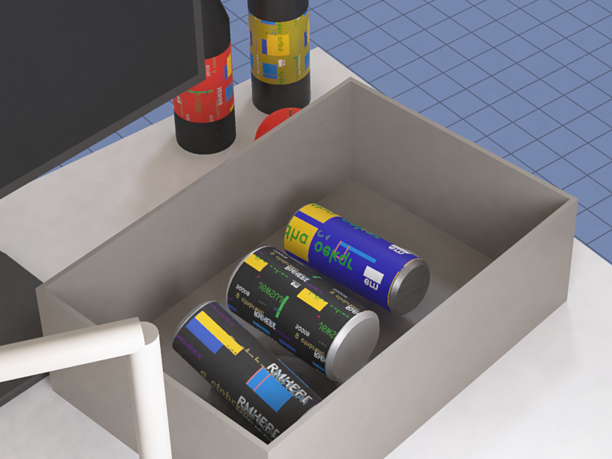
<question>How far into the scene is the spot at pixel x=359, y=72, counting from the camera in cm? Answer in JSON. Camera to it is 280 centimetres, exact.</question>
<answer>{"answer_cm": 280}</answer>
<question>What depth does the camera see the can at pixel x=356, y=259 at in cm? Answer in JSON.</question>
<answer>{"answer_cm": 150.1}</answer>
